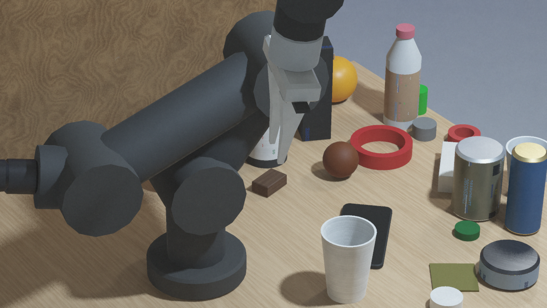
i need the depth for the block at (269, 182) approx. 250 cm
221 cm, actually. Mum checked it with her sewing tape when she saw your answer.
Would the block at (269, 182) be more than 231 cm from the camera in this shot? no
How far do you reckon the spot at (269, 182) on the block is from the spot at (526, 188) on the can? approx. 35 cm
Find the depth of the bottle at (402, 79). approx. 232 cm
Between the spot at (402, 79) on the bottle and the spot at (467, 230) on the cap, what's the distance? approx. 29 cm
